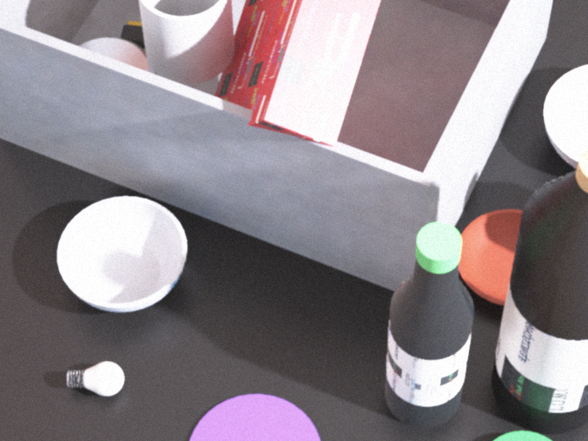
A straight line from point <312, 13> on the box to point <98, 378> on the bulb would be 13 in long.
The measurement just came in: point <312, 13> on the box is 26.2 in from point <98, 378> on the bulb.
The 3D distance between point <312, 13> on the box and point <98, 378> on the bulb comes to 26.2 in.
